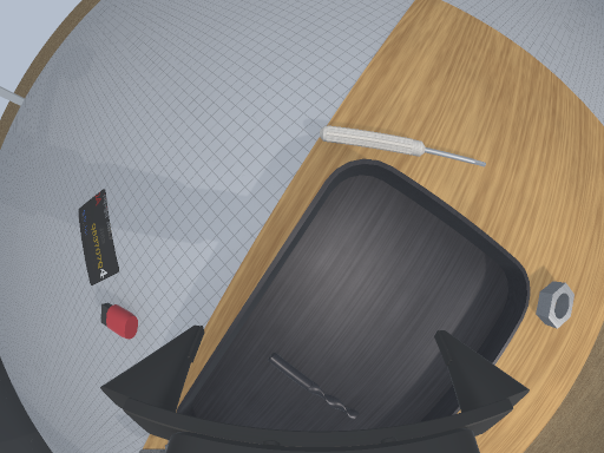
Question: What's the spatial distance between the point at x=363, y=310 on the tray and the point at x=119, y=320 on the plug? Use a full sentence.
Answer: The distance from the point at x=363, y=310 on the tray to the point at x=119, y=320 on the plug is 194 millimetres.

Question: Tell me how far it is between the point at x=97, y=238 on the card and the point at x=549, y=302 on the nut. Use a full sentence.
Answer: Measured point to point, the point at x=97, y=238 on the card and the point at x=549, y=302 on the nut are 400 millimetres apart.

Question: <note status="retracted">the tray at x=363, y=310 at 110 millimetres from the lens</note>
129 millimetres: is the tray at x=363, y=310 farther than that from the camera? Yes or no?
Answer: yes

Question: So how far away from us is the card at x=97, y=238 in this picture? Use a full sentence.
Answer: The distance between the lens and the card at x=97, y=238 is 199 millimetres.

